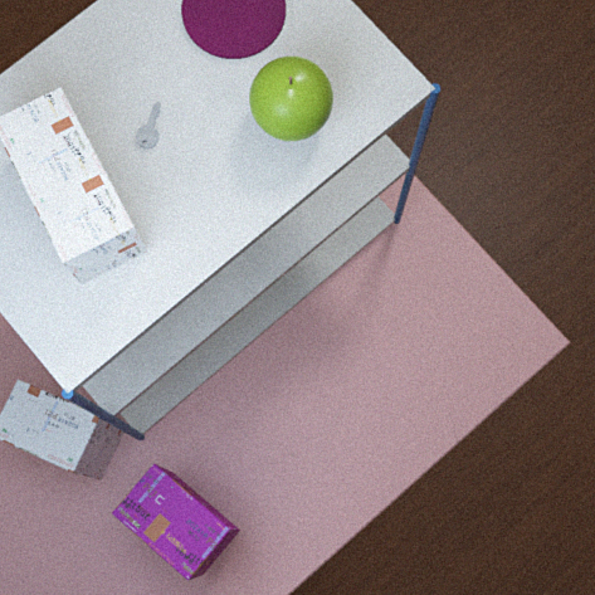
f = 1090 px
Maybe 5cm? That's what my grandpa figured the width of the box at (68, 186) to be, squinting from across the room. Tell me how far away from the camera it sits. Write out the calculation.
Actual size ≈ 5.9 cm
Edge pixels: (33, 204), (103, 168)
Apparent size = sqrt((103 - 33)^2 + (204 - 168)^2) = 79 px
Depth = focal length * actual size / apparent size = 1090 * 5.9 / 79 = 81.4 cm
